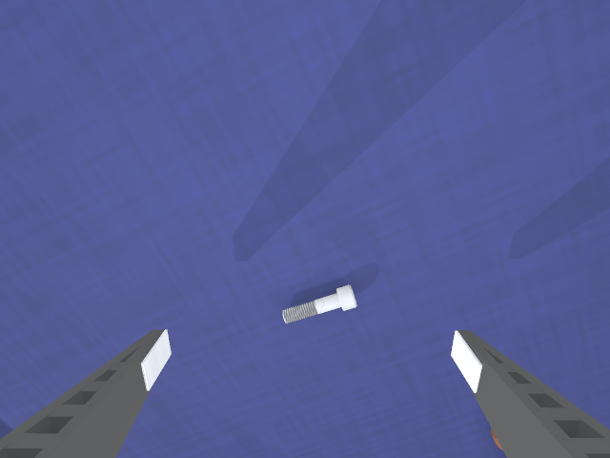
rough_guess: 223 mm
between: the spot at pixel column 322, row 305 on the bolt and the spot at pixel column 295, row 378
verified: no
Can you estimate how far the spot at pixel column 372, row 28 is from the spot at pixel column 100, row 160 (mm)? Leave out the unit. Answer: 106
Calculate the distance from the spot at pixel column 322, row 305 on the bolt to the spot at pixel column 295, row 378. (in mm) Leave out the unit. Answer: 46
